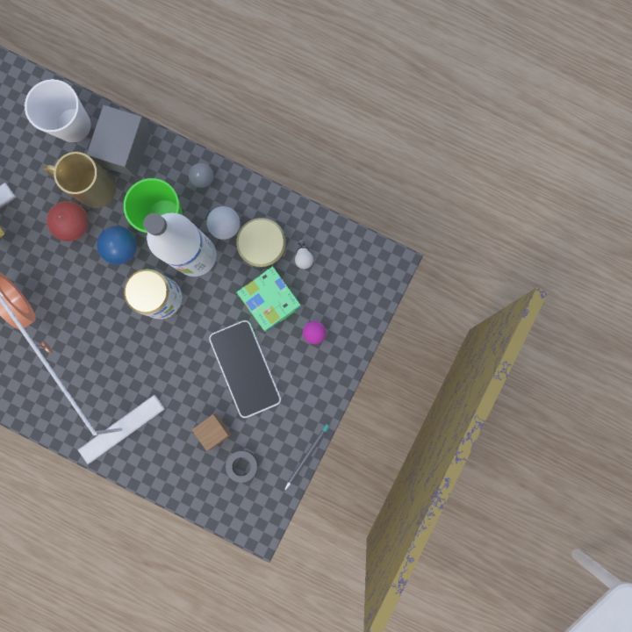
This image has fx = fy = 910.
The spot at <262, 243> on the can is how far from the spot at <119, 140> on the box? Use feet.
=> 1
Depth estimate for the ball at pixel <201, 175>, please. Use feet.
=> 5.1
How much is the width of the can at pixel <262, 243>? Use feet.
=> 0.3
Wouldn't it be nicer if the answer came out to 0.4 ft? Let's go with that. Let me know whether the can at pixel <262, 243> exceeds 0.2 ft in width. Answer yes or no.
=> yes
